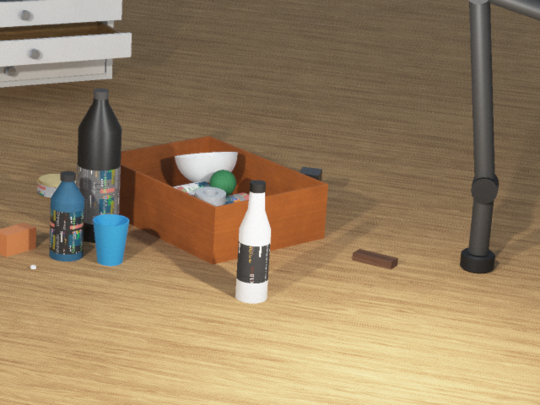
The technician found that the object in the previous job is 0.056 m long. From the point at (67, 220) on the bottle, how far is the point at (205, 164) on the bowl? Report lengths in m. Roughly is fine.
0.4 m.
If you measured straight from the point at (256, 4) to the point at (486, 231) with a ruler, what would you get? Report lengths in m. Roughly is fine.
2.5 m.
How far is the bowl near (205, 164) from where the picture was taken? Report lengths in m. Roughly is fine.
3.7 m.
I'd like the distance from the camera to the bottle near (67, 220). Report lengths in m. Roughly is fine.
3.4 m.
